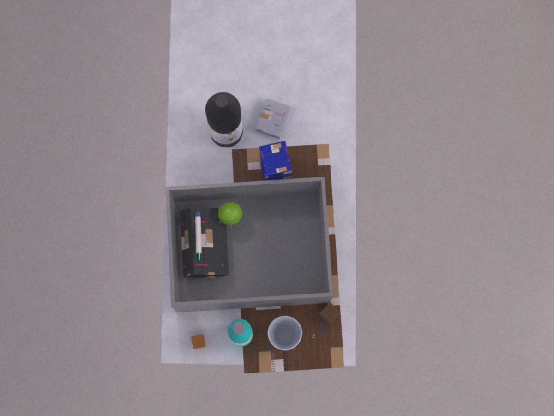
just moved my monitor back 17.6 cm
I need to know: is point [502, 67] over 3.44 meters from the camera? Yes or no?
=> Yes
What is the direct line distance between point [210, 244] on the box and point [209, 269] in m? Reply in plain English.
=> About 0.07 meters apart.
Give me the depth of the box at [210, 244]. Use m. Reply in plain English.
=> Depth: 3.1 meters.
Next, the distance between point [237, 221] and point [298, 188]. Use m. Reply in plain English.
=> Roughly 0.18 meters in a straight line.
